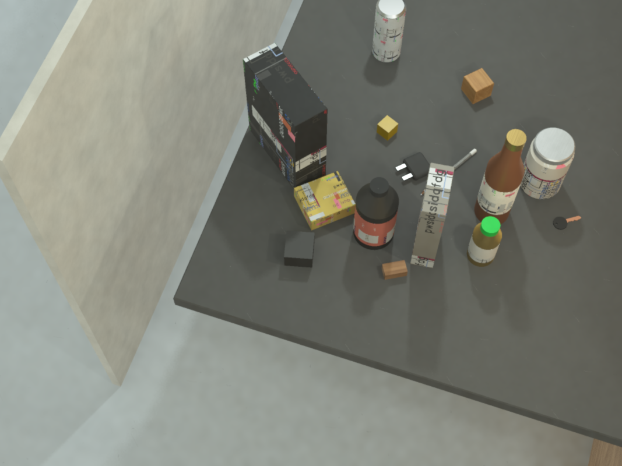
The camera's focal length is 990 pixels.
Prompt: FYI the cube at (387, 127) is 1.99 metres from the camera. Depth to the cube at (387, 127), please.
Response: 1.99 metres

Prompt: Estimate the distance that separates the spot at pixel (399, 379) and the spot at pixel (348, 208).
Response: 0.76 metres

